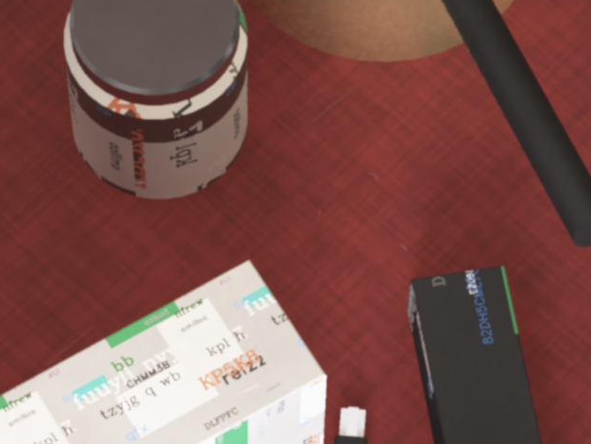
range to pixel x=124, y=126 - 1.62 m
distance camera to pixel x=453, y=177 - 1.7 m
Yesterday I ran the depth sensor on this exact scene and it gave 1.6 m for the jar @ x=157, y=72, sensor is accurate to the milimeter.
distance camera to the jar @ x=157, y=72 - 1.6 m
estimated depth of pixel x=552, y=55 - 1.73 m
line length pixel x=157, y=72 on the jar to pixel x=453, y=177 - 0.18 m
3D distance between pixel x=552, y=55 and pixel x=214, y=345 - 0.36 m
